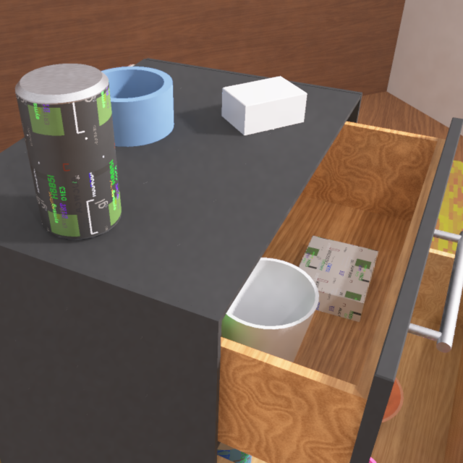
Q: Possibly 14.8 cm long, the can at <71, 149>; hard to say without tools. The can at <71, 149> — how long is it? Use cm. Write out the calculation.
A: Distance ≈ 43.3 cm
Endpoints: (57, 64), (92, 237)
Span in the image = √((92 − 57)² + (237 − 64)²) = 177 px
Focal length ≈ 570 px
True span = distance × span in the image / focal length = 43.3 × 177 / 570 = 13.4 cm
